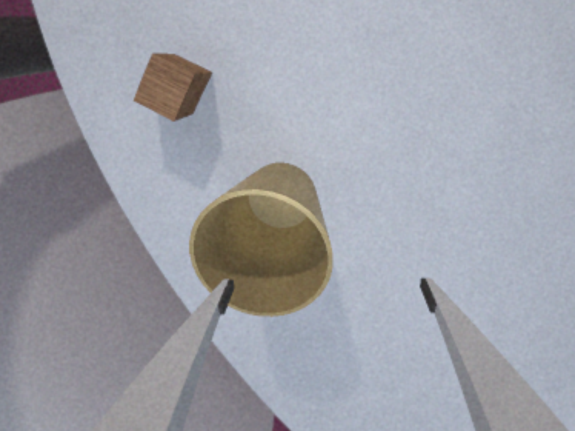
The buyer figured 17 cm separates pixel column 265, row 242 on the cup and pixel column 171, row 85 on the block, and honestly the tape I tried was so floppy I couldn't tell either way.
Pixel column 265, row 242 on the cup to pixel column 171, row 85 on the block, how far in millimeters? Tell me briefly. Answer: About 148 mm.
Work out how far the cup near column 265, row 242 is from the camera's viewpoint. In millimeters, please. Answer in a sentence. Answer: The cup near column 265, row 242 sits about 286 mm away.
